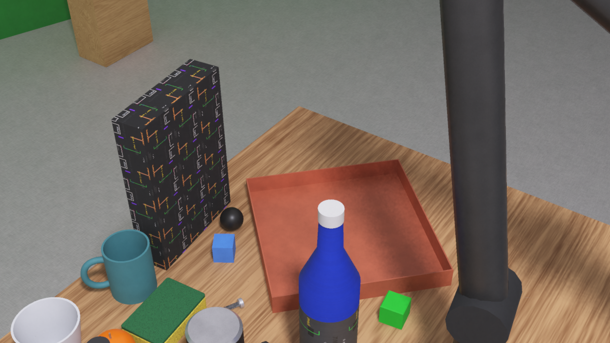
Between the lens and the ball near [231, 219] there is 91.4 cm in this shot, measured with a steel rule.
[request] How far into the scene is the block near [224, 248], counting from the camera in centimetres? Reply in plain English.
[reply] 87.4 cm from the camera.
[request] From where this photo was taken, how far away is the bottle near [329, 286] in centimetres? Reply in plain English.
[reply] Depth: 65 cm.
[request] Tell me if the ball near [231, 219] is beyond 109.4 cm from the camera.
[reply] no
